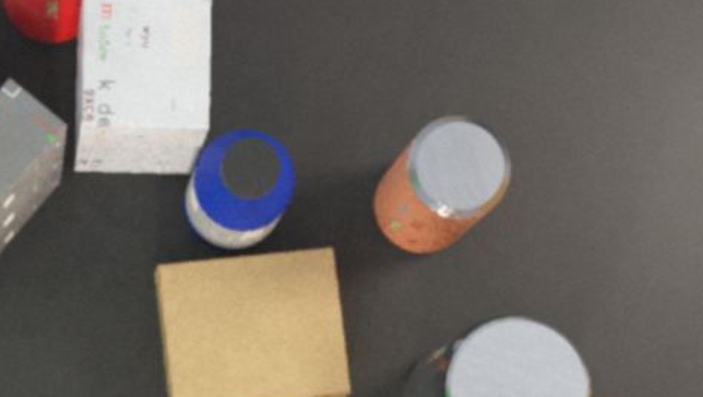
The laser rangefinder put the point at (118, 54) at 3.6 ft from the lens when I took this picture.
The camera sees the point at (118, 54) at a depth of 3.6 ft.
